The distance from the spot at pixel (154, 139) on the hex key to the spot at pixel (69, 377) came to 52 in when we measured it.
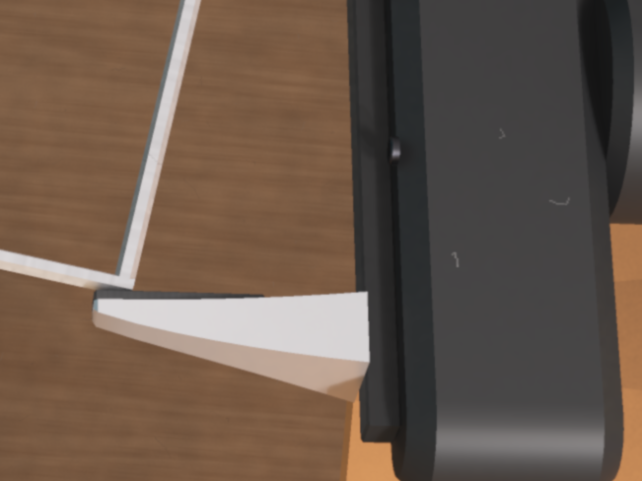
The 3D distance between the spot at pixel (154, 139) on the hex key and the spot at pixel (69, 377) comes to 52 in.
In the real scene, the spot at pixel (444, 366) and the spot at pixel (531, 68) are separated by 2.3 in, point to point.
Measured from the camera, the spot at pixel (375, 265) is 19.9 in away.
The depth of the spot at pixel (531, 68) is 20.2 in.
